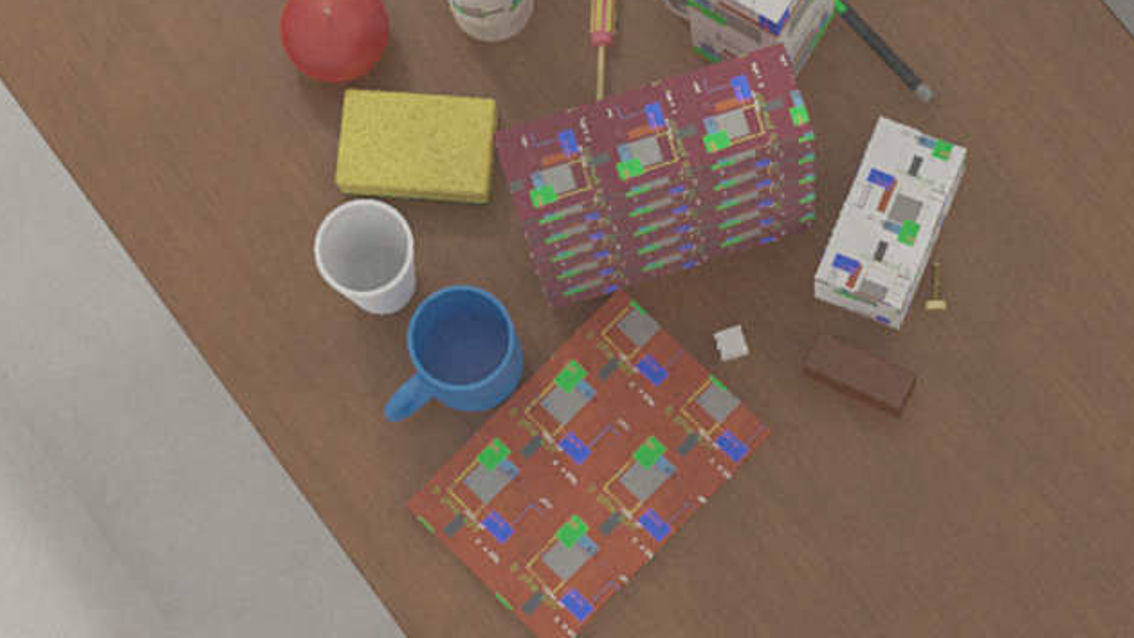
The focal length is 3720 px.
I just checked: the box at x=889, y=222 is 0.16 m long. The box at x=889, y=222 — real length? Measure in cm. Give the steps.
True size = 16.0 cm (your figure)
Answer: 16.0 cm
